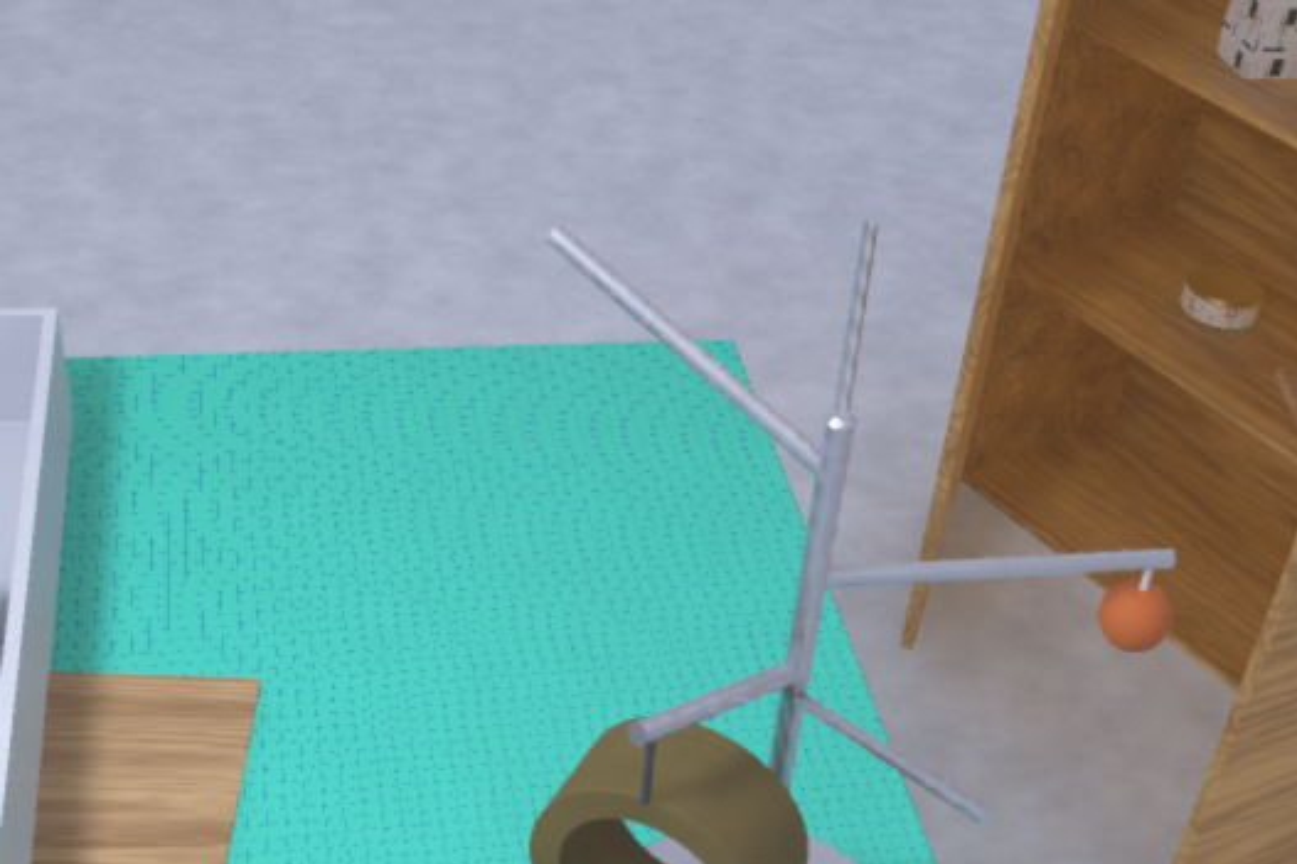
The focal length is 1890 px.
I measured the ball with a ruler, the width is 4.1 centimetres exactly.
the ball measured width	4.1 centimetres
